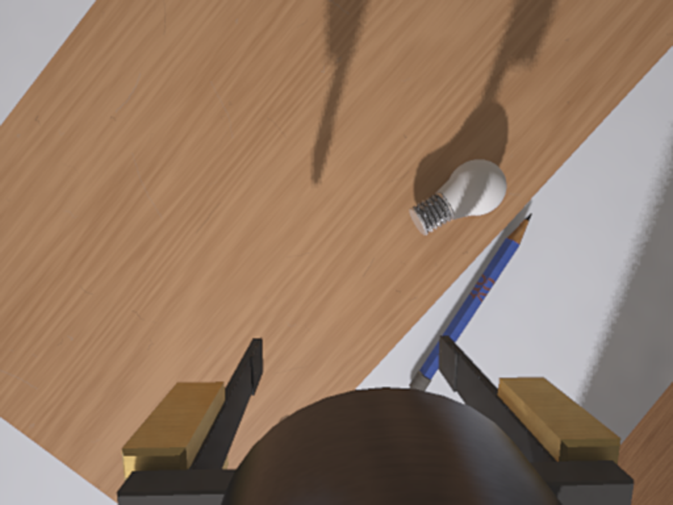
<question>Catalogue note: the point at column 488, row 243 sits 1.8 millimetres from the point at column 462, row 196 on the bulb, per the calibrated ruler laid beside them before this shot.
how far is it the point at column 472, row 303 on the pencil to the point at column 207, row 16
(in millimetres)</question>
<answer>210 millimetres</answer>
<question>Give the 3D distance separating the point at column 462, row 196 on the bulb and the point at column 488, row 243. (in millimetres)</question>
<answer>That 1.8 millimetres doesn't fit this picture. I'd estimate 43 millimetres.</answer>
